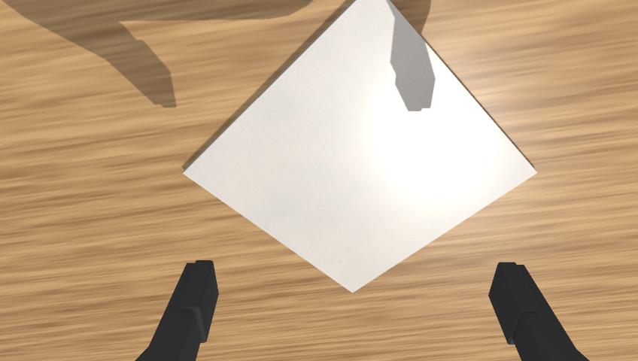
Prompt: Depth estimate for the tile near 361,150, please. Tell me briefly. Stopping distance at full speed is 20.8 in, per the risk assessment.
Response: Close to 7.2 in.

